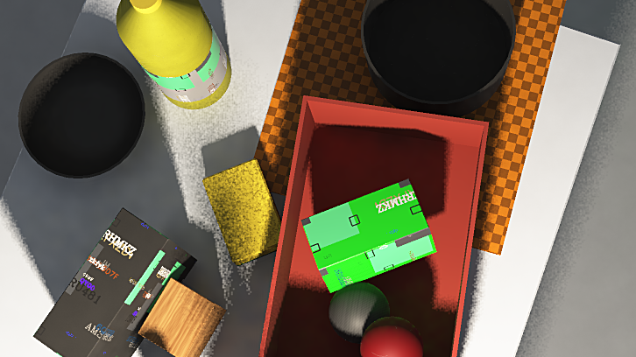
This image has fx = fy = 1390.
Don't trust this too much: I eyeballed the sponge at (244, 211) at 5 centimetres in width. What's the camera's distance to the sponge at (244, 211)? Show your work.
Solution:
Actual span ≈ 6.7 cm
Opposite edges: (218, 223), (273, 201)
Span in the image = √((273 - 218)² + (223 - 201)²) = 59 px
Depth = focal length × actual span / span in the image = 1390 × 6.7 / 59 = 157.8 cm
